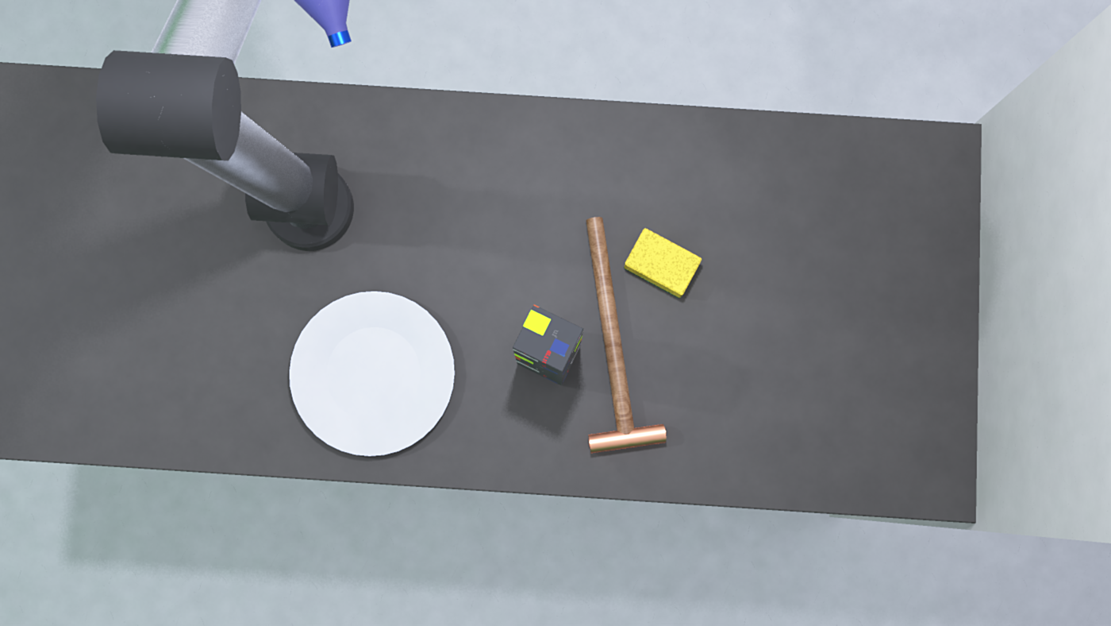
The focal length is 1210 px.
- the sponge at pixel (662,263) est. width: 0.07 m
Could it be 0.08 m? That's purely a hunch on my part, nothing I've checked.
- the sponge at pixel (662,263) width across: 0.07 m
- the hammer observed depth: 1.76 m
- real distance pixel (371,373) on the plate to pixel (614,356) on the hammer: 0.36 m
